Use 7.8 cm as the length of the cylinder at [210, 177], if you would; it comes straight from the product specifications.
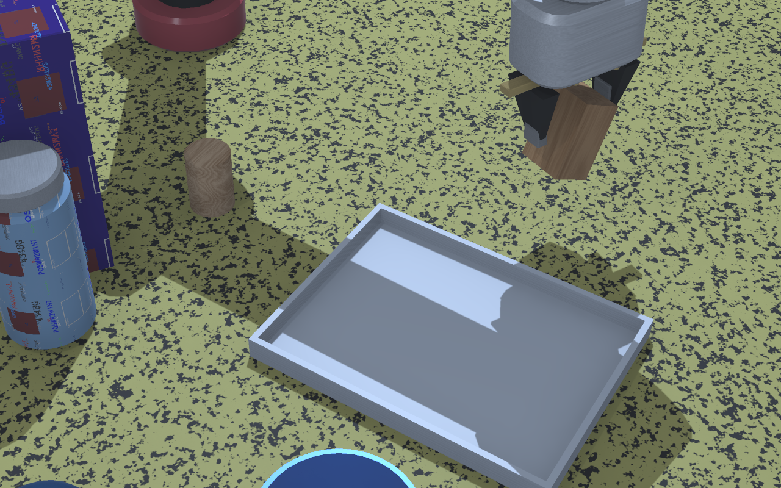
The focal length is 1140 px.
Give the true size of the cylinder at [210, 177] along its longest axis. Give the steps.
True size ≈ 7.8 cm (your figure)
Answer: 7.8 cm
